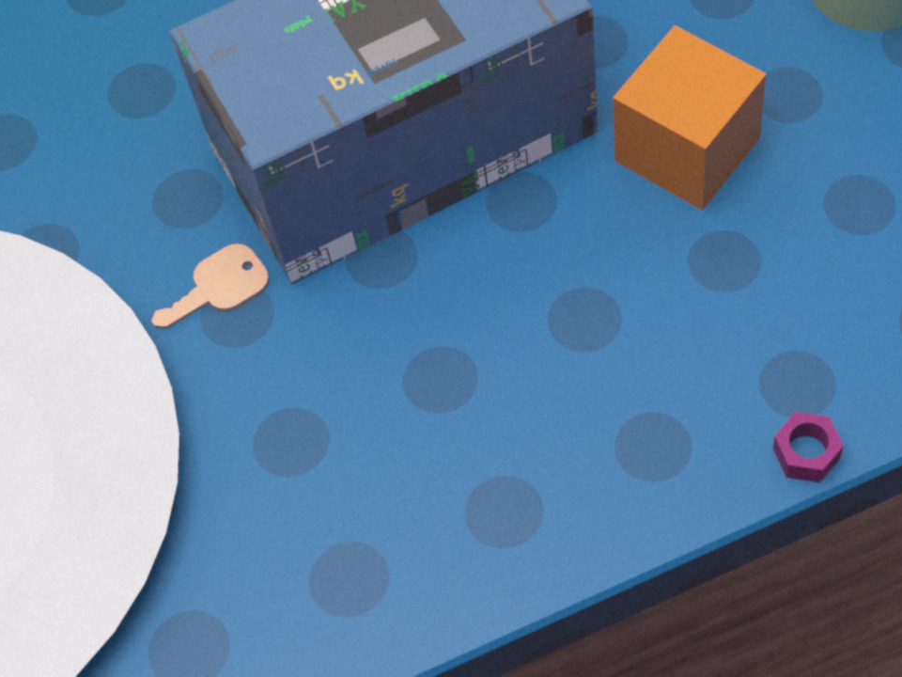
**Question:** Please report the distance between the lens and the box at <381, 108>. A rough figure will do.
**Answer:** The camera is 56 centimetres from the box at <381, 108>.

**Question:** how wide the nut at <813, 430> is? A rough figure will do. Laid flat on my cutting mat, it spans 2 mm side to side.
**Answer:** It looks closer to 2 centimetres, so I'd double-check that 2 mm.

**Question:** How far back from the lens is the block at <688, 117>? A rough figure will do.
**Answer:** About 60 centimetres.

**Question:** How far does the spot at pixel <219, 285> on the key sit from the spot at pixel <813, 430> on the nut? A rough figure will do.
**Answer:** Close to 21 centimetres.

